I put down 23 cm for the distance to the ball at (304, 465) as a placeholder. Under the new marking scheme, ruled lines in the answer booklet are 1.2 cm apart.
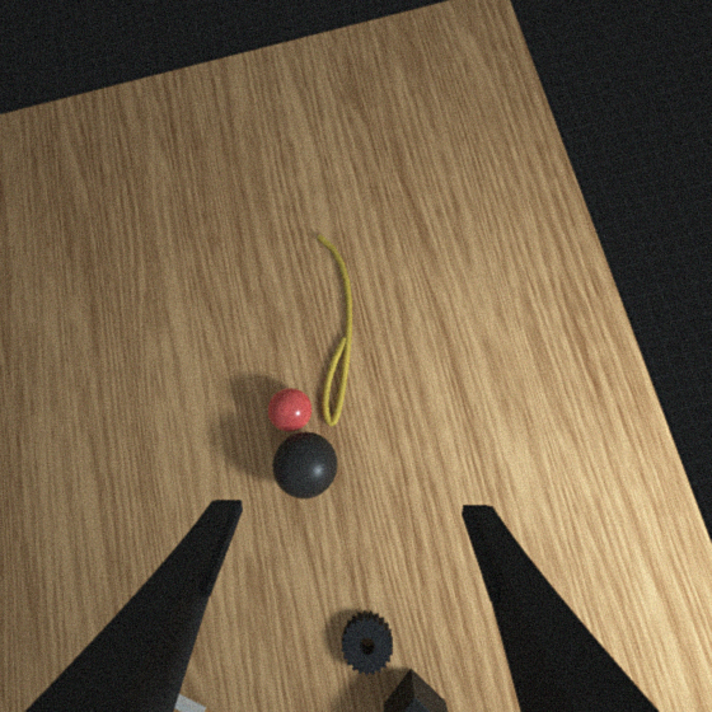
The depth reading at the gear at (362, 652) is 33.1 cm.
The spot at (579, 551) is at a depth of 34.6 cm.
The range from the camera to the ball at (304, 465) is 31.8 cm.
